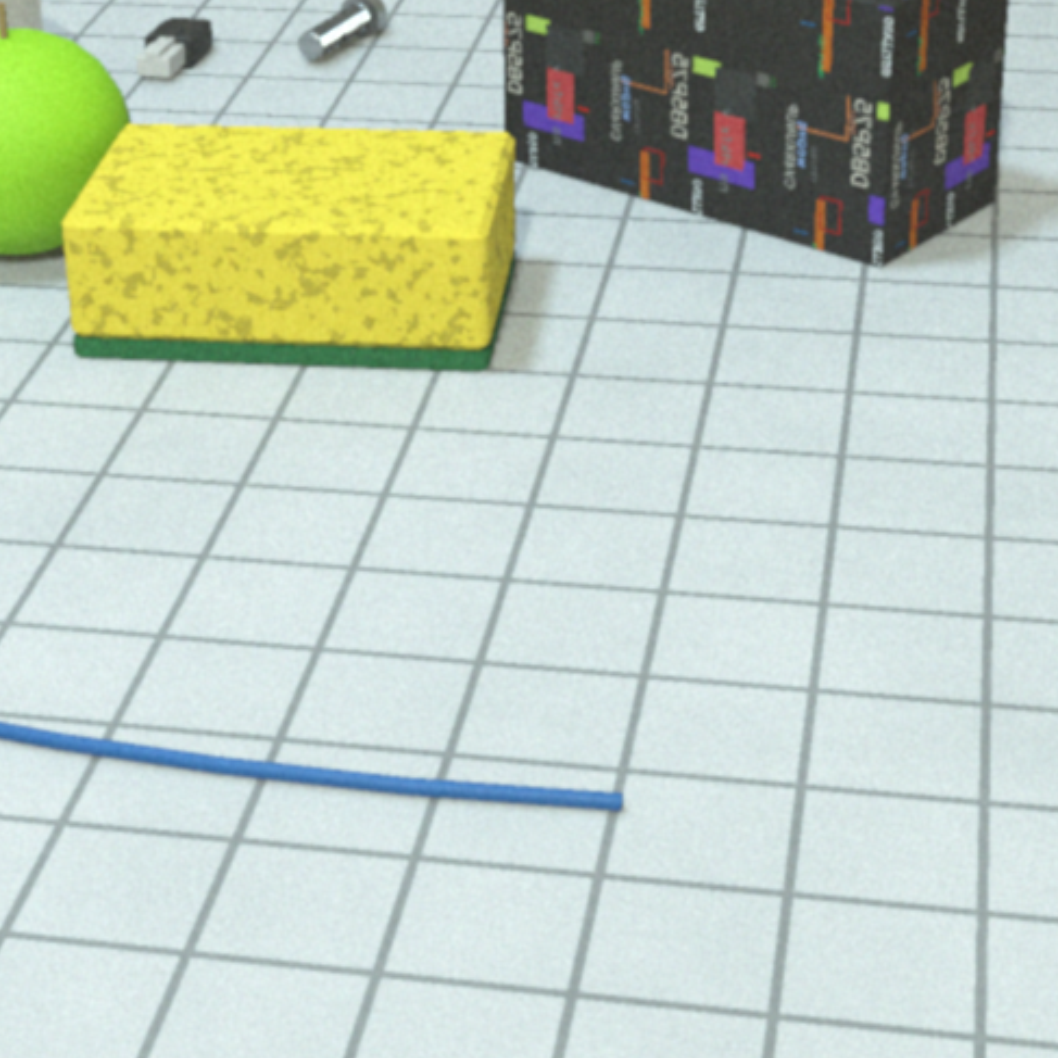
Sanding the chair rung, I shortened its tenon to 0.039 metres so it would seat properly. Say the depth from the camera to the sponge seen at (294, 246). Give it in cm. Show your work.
Actual span ≈ 11.9 cm
Edge pixels: (63, 242), (515, 252)
Span in pixels = √((515 - 63)² + (252 - 242)²) = 452 px
Focal length ≈ 2750 px
Depth = focal length · actual span / span in pixels = 2750 · 11.9 / 452 = 72.4 cm
